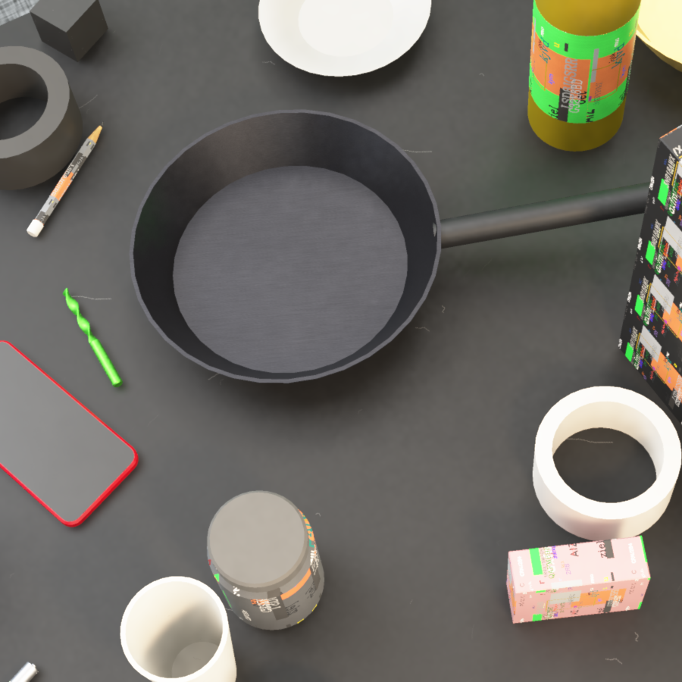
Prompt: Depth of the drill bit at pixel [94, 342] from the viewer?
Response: About 1194 millimeters.

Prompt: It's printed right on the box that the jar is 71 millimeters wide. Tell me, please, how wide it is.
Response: 71 millimeters.

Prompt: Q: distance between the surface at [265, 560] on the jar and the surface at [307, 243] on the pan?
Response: About 309 millimeters.

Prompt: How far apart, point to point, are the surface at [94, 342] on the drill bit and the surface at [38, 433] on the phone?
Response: About 85 millimeters.

